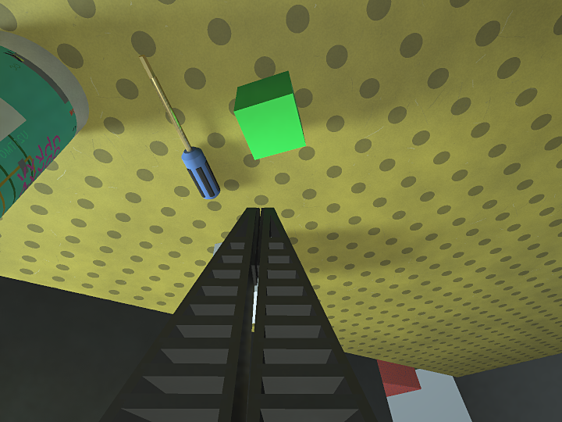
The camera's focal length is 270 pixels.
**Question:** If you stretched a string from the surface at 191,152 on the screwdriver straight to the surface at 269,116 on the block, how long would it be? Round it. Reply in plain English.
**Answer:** Just about 6 cm.

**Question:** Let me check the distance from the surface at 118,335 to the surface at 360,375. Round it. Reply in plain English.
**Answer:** approx 72 cm

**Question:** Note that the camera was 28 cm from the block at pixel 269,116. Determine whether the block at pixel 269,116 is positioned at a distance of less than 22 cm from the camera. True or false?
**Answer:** false

